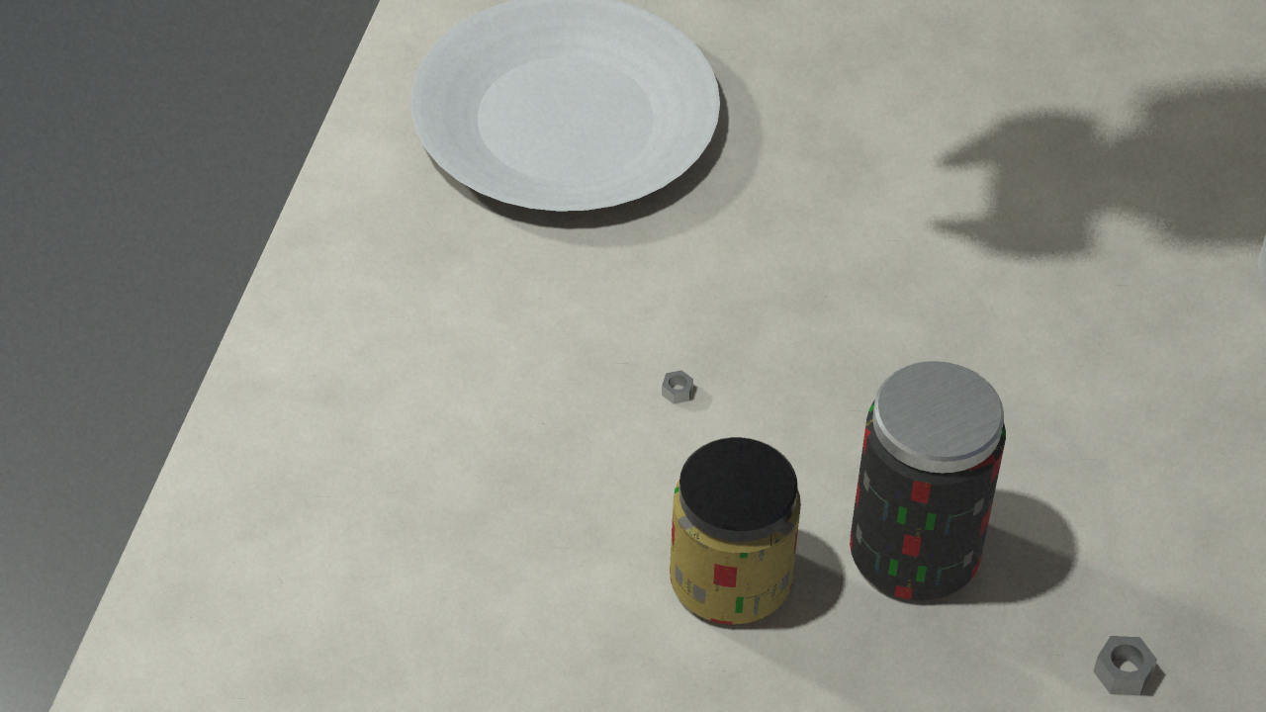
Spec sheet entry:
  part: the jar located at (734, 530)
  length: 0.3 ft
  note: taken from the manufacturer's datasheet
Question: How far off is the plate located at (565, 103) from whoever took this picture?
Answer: About 4.9 ft.

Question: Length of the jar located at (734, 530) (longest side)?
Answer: 0.3 ft.

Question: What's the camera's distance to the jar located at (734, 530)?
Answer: About 4 ft.

